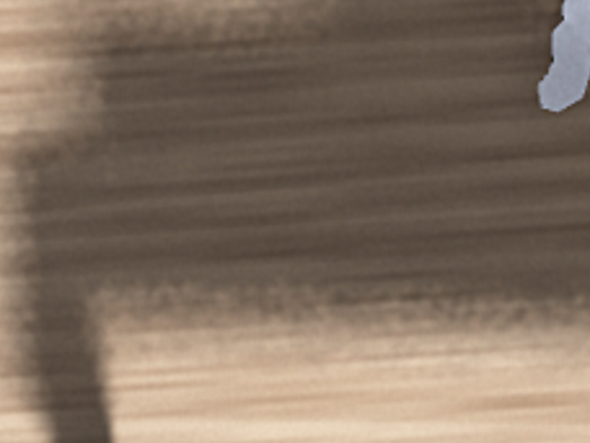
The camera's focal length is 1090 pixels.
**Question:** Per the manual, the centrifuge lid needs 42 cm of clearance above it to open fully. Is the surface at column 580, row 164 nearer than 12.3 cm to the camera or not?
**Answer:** No.

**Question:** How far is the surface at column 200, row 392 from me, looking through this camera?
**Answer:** 17 cm.

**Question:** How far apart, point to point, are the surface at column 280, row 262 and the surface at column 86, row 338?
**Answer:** 3.2 cm.

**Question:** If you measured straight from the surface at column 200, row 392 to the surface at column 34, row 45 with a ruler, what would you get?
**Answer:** 5.8 cm.

